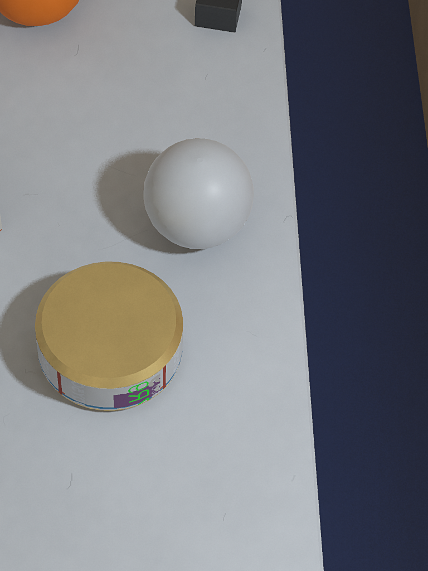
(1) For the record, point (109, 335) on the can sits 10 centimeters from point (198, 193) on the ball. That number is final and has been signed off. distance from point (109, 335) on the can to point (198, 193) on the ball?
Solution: 10 centimeters
